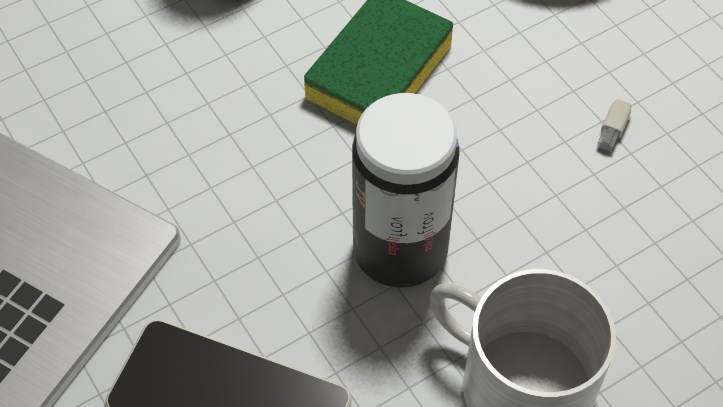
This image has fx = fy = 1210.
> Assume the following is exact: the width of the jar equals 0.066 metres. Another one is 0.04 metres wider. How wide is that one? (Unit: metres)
0.106 metres
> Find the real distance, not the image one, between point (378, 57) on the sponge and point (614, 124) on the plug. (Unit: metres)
Approximately 0.188 metres
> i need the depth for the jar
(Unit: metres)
Approximately 0.754 metres
